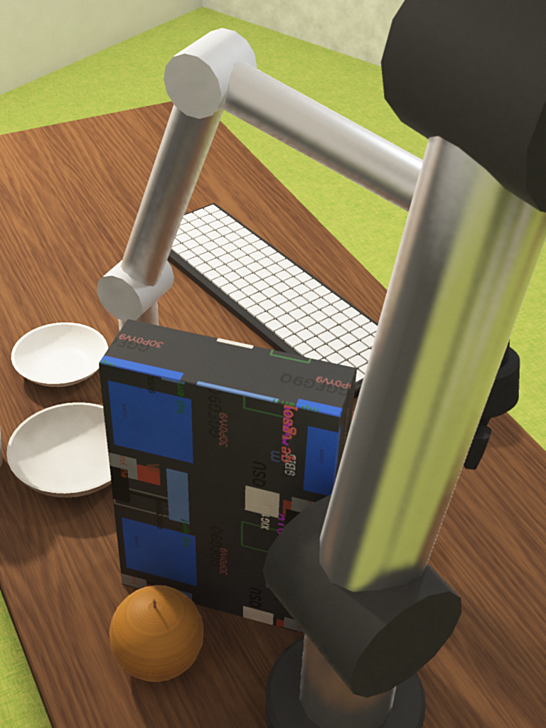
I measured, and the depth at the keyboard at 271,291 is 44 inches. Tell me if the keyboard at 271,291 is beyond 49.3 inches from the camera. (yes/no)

No

